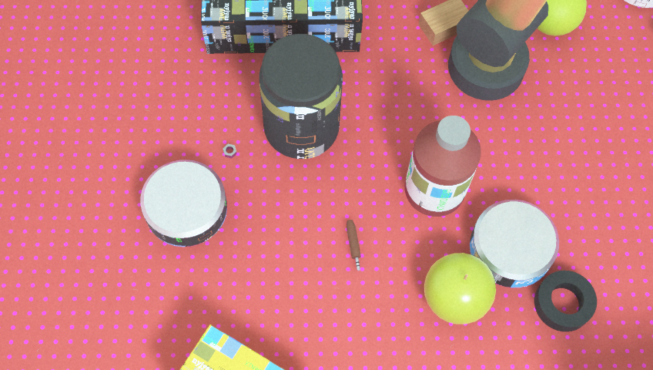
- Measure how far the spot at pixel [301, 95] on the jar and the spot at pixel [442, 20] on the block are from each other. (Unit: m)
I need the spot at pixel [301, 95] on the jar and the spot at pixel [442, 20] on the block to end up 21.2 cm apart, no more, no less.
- ~0.243 m
